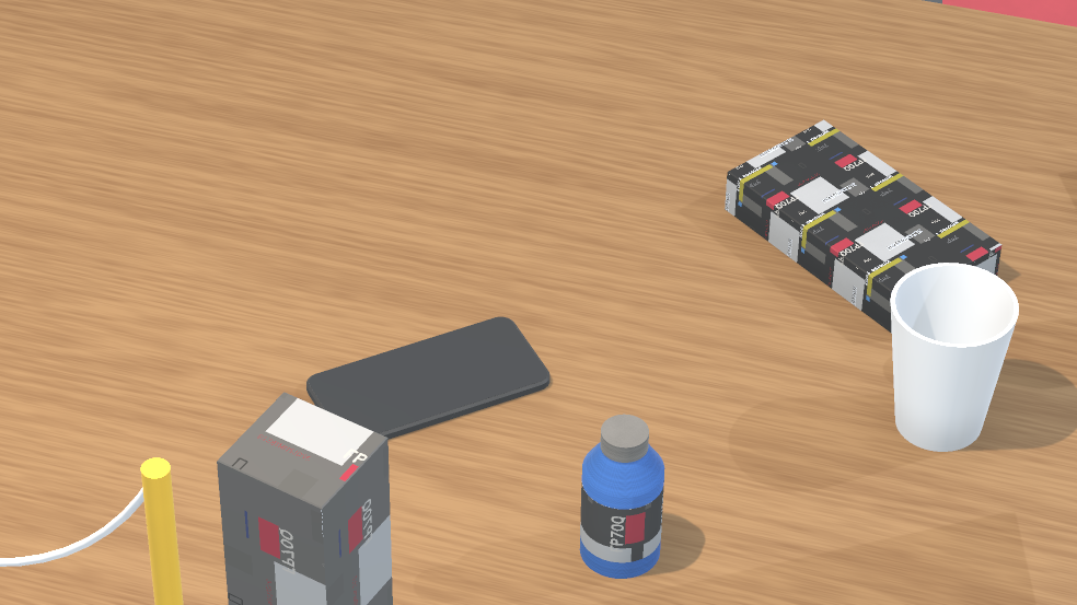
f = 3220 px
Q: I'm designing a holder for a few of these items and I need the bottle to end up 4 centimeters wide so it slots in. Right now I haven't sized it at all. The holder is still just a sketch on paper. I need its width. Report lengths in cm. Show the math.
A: Distance from the camera ≈ 201.8 cm
Edge pixels: (581, 495), (662, 497)
Size in pixels = √((662 - 581)² + (497 - 495)²) = 81 px
Actual size = distance from the camera · size in pixels / focal length = 201.8 · 81 / 3220 = 5.1 cm
